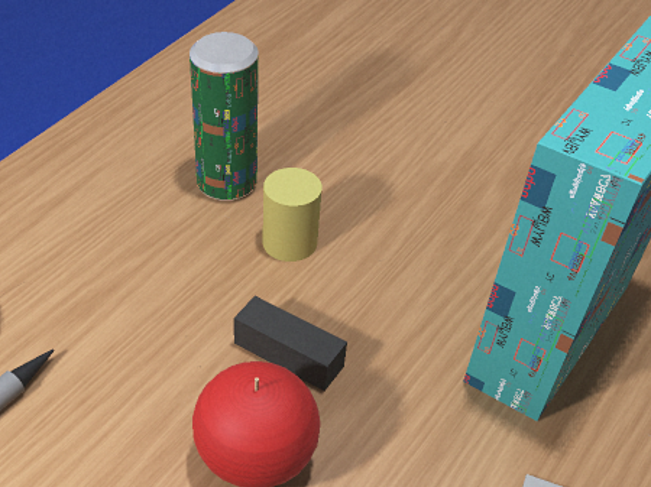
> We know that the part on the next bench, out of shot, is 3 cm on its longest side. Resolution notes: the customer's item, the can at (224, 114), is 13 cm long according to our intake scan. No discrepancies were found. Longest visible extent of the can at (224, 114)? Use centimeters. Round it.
13
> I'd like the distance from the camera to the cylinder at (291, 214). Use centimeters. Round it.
64
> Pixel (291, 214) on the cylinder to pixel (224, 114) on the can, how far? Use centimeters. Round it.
9
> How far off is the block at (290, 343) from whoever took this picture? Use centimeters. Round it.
59
